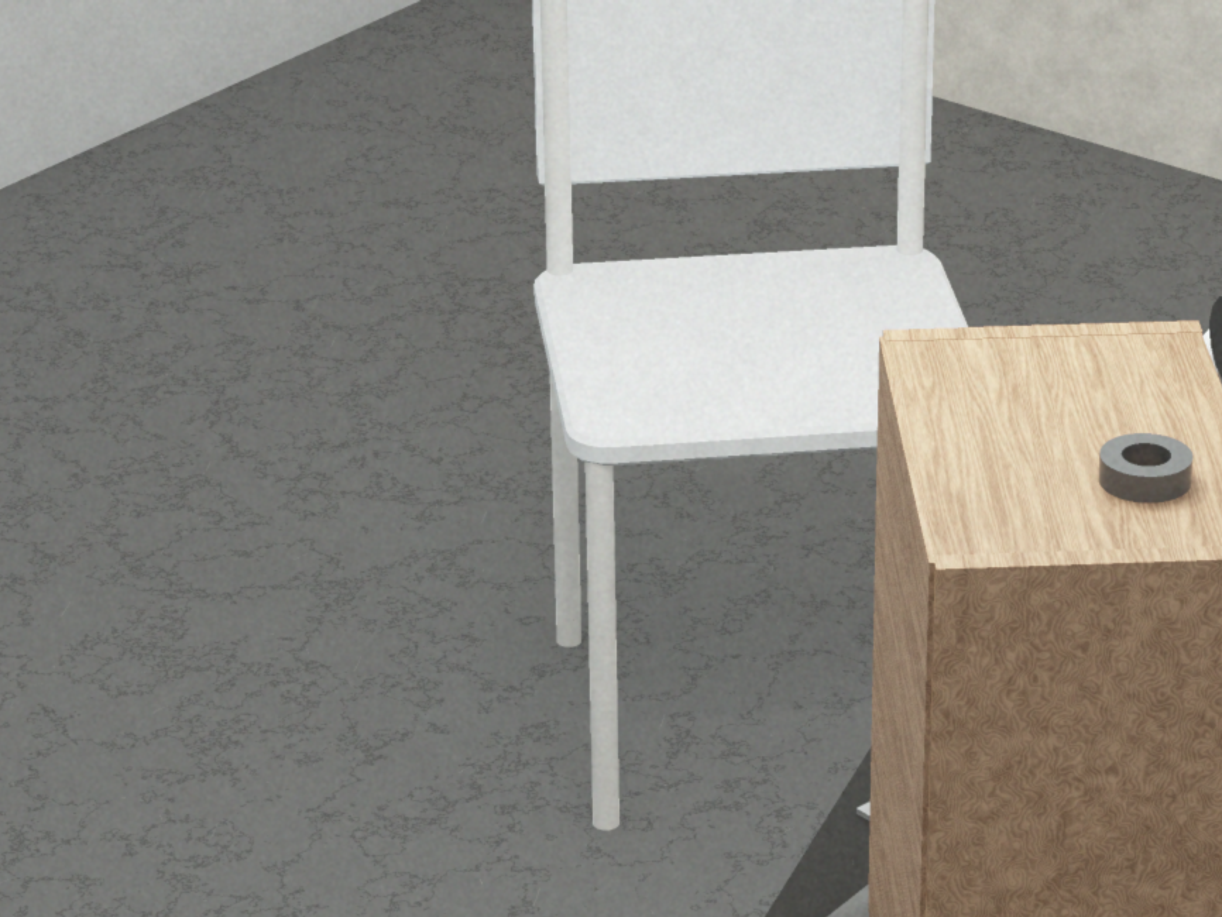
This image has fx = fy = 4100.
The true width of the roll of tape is 0.06 meters.
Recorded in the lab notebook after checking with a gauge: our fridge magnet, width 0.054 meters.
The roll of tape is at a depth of 2.6 meters.
